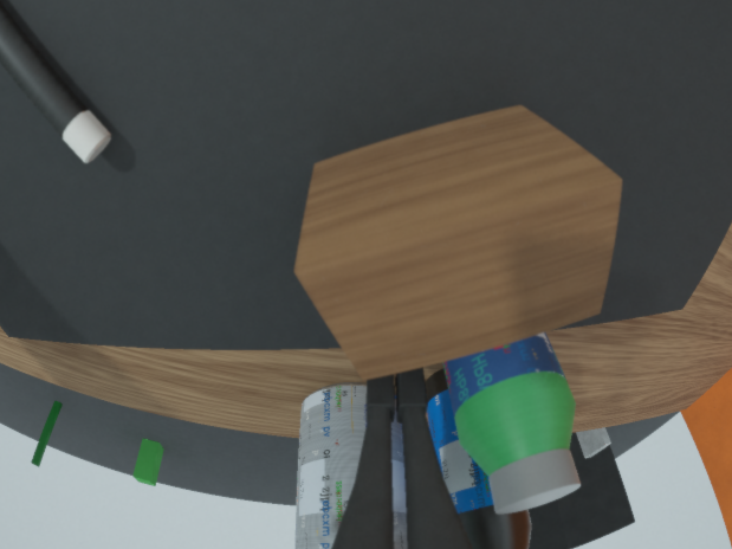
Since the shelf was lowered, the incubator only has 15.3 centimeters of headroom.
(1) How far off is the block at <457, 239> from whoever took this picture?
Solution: I'd say 7 centimeters.
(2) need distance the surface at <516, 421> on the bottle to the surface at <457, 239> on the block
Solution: The distance is about 6.7 centimeters.
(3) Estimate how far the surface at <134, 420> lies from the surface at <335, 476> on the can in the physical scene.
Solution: They're about 272.3 centimeters apart.
